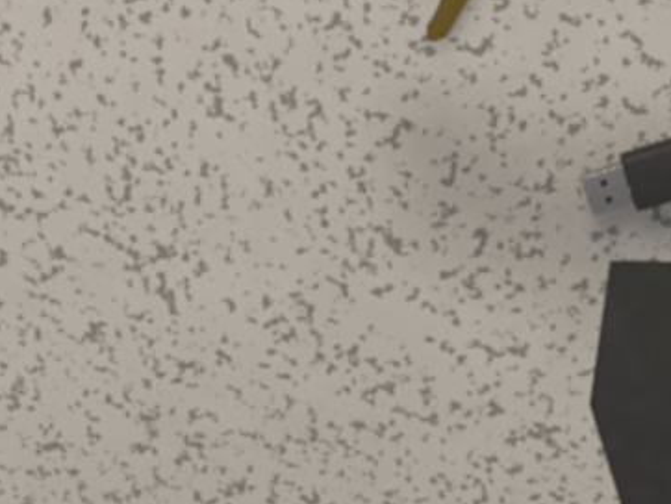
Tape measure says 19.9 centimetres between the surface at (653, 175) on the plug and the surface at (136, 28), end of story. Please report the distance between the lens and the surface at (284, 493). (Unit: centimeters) 44
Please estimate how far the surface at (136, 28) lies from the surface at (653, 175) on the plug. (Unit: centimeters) 19.9
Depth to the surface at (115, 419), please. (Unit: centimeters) 44.1
